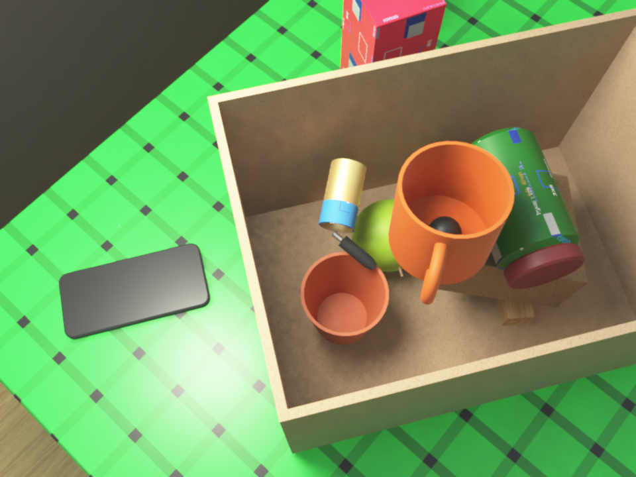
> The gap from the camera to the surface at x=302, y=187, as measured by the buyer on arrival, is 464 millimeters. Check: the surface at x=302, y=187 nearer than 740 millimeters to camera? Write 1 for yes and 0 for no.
1
